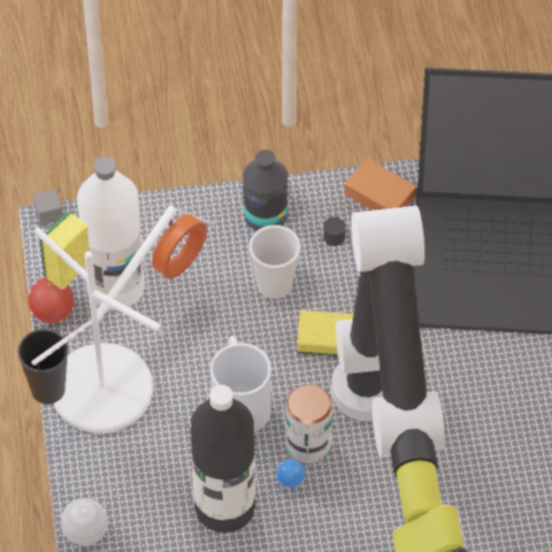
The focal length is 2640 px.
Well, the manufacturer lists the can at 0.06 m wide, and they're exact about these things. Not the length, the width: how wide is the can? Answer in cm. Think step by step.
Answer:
Actual size ≈ 6.0 cm (your figure)
There's nothing to calculate: the width is 6.0 cm.
